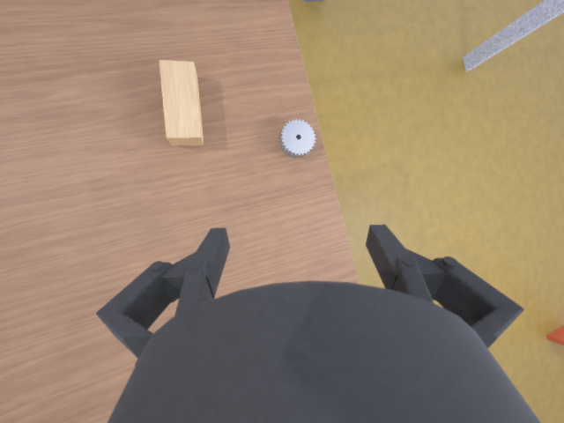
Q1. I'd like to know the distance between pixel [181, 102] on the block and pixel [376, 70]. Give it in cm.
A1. Around 157.8cm.

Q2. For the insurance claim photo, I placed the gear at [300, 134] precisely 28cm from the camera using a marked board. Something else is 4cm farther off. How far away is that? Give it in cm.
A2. 32cm.

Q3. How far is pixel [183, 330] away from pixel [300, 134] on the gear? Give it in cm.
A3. Around 27.2cm.

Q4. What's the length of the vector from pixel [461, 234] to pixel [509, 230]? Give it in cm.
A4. Around 45.4cm.

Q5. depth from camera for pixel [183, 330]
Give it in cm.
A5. Around 3.7cm.

